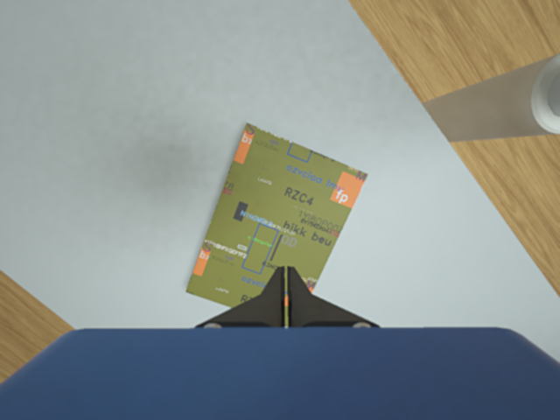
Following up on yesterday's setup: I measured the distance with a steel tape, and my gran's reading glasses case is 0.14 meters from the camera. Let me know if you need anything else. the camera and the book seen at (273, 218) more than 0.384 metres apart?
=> No.
